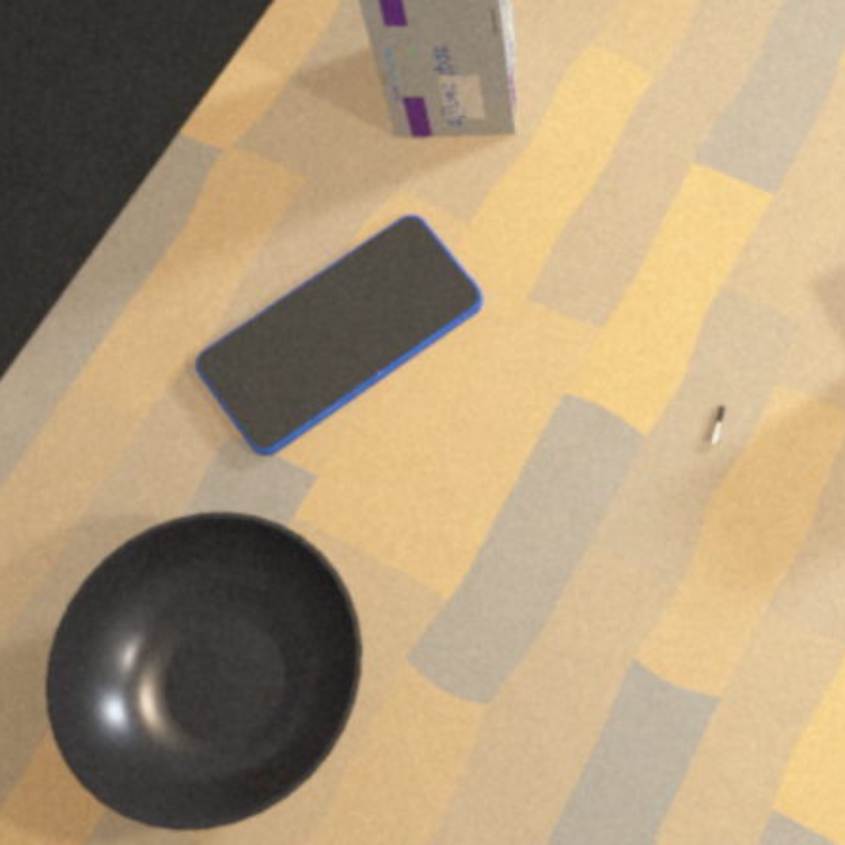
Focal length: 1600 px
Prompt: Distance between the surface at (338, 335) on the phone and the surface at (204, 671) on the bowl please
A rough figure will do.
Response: about 20 cm

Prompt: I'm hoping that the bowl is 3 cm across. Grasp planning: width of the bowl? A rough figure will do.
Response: about 15 cm

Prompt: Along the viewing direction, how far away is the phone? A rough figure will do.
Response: about 92 cm

